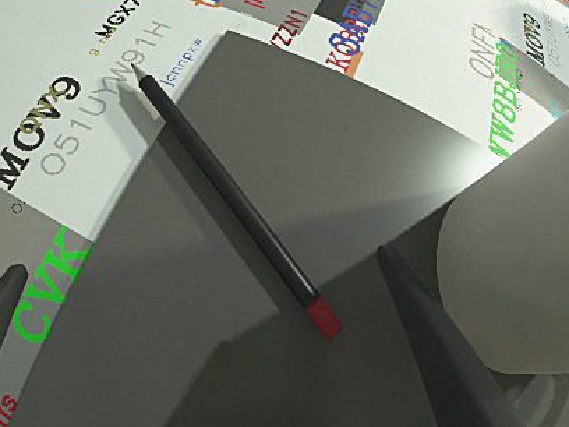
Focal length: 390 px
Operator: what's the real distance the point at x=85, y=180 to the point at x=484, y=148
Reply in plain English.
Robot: Measured in 3D, the distance from the point at x=85, y=180 to the point at x=484, y=148 is 0.185 m.
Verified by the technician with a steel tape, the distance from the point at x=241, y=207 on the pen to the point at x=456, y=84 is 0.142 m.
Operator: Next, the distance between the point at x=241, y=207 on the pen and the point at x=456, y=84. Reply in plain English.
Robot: A string stretched from the point at x=241, y=207 on the pen to the point at x=456, y=84 would measure 0.142 m.
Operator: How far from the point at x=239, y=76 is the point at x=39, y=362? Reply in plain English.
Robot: A string stretched from the point at x=39, y=362 to the point at x=239, y=76 would measure 0.143 m.
